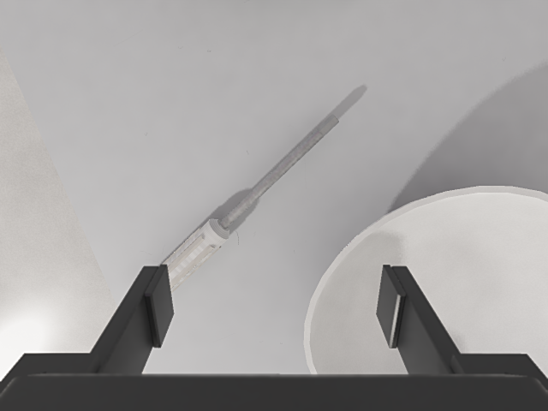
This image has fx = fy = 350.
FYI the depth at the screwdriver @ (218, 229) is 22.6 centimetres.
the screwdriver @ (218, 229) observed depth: 22.6 centimetres
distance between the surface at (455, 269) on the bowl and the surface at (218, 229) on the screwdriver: 17 centimetres
